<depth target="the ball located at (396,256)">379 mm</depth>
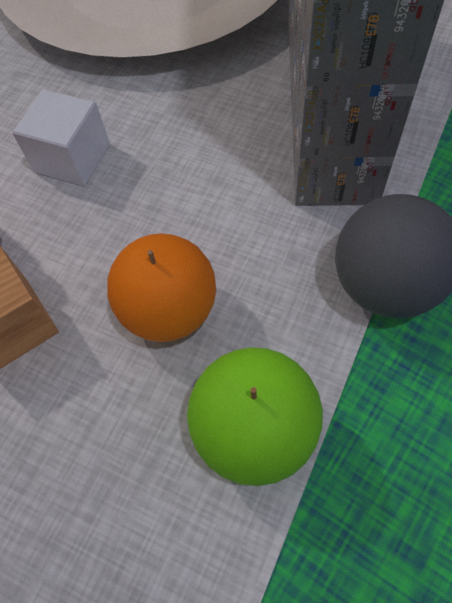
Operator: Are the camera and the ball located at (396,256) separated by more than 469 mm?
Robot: no
